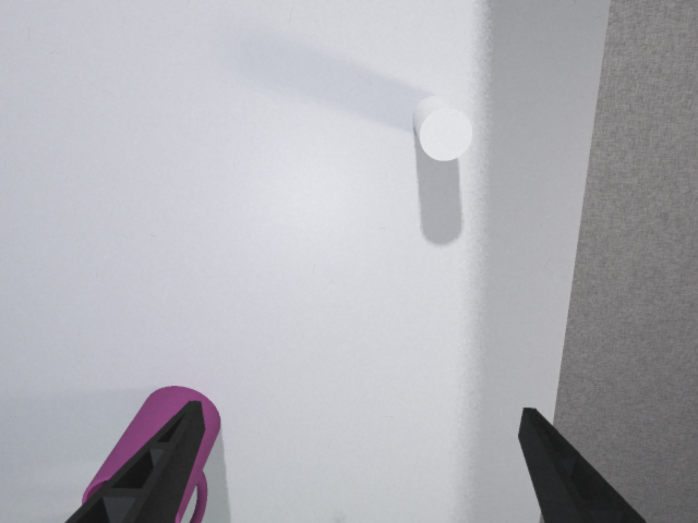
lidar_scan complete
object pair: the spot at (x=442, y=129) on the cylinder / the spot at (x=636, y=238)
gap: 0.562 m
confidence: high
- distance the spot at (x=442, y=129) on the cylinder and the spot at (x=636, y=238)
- I'll go with the given 0.562 m.
